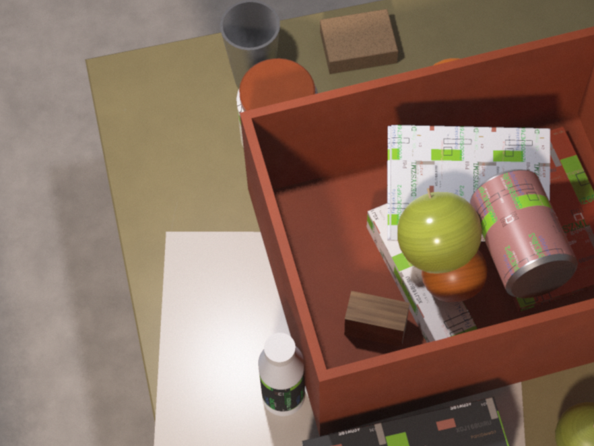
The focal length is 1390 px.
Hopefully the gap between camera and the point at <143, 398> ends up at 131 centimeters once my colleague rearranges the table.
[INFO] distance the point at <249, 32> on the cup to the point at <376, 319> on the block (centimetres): 38
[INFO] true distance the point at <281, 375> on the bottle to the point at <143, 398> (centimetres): 81
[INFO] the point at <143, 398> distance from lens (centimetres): 212
